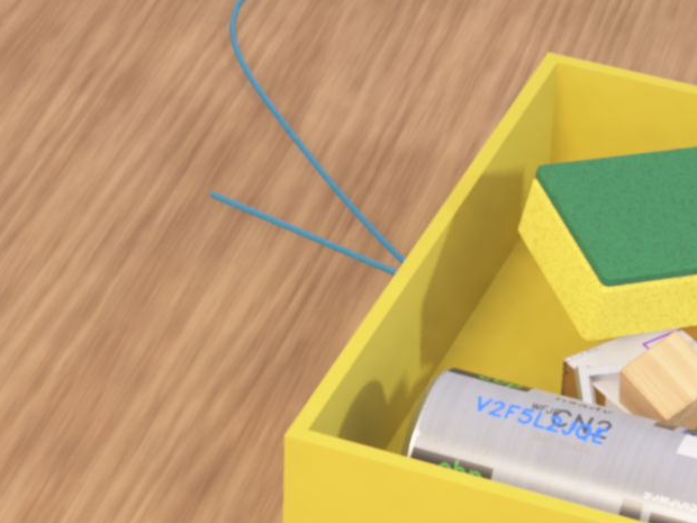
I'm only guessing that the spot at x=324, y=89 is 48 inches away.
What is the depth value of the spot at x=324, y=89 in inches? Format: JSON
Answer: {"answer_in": 56.4}
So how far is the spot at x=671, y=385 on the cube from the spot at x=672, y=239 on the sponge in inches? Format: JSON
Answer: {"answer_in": 3.1}
